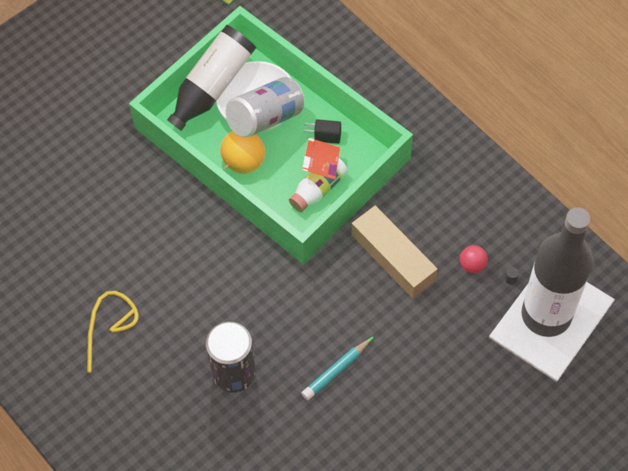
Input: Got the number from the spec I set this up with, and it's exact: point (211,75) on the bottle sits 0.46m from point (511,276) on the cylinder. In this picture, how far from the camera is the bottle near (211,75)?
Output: about 1.78m
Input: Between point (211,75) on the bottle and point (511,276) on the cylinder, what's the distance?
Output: 0.46m
